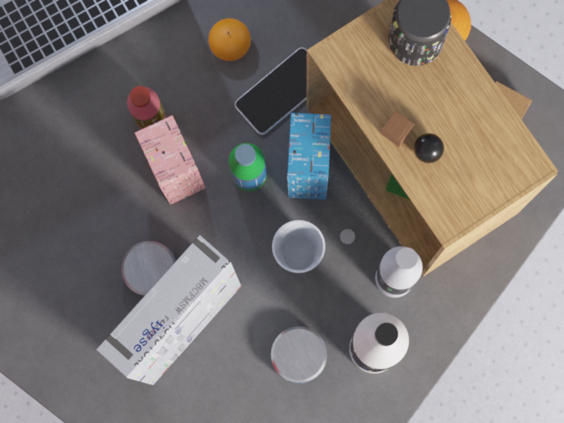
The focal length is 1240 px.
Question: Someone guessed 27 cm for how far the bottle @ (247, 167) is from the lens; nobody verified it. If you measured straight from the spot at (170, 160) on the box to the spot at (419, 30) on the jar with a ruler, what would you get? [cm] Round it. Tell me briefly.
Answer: Looks like 44 cm.

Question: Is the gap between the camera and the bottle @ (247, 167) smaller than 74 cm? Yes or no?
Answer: No

